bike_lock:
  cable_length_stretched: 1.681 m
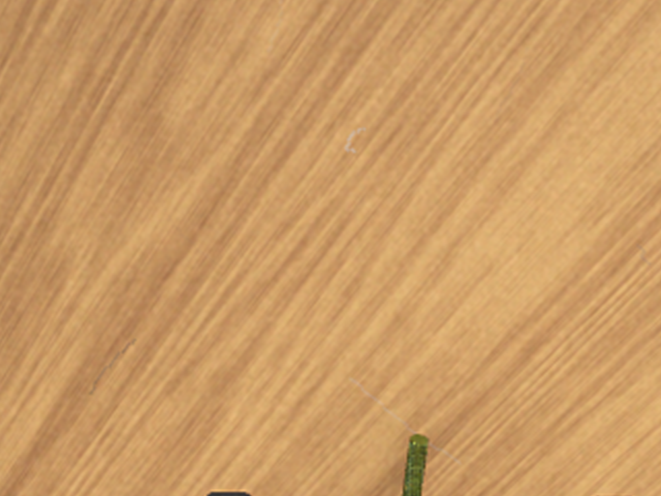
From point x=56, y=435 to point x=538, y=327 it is 0.148 m.
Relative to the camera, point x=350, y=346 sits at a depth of 0.157 m.
